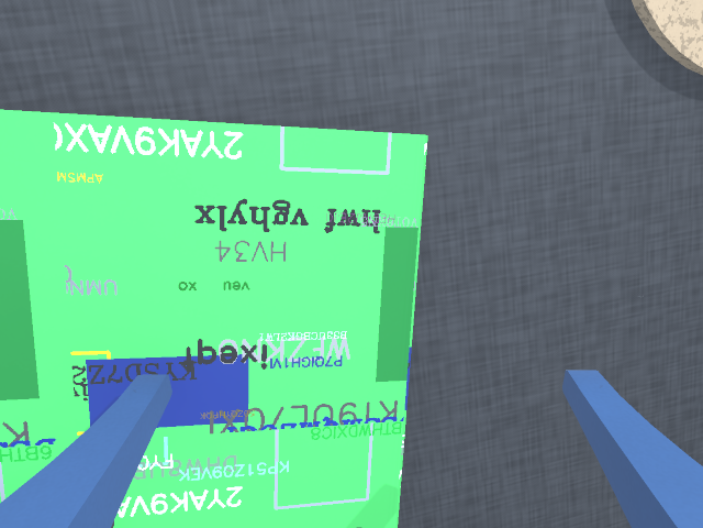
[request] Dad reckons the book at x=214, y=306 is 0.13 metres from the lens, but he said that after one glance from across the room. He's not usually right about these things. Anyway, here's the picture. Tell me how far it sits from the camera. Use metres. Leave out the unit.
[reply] 0.118
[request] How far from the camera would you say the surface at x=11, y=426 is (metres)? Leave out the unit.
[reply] 0.114
